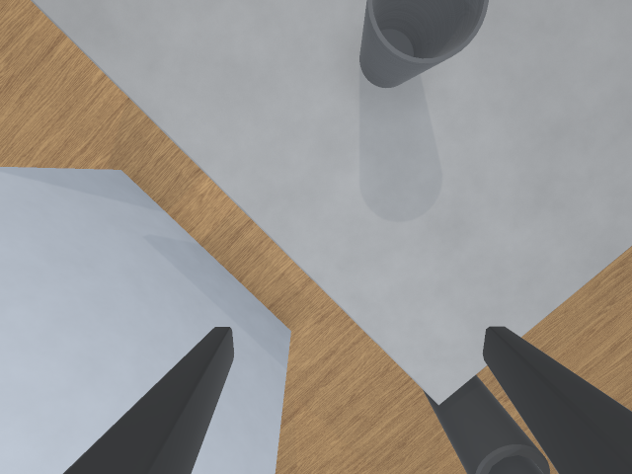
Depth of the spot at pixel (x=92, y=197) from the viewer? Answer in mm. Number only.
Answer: 746
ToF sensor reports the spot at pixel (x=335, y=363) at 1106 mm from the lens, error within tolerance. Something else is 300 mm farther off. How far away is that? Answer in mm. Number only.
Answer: 1406
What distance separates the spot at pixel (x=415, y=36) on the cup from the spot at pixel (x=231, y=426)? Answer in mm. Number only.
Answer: 611
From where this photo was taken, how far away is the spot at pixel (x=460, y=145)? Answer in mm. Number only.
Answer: 350
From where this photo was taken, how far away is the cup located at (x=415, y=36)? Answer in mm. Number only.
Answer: 316
